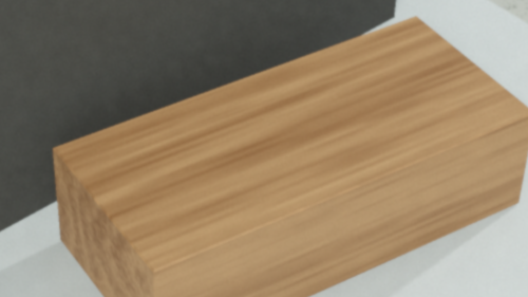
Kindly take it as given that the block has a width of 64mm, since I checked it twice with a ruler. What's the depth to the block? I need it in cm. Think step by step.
Actual size = 6.4 cm (from the question)
Edge pixels: (252, 75), (344, 280)
Apparent size = √((344 − 252)² + (280 − 75)²) = 225 px
Focal length ≈ 1460 px
Depth = focal length × actual size / apparent size = 1460 × 6.4 / 225 = 41.5 cm
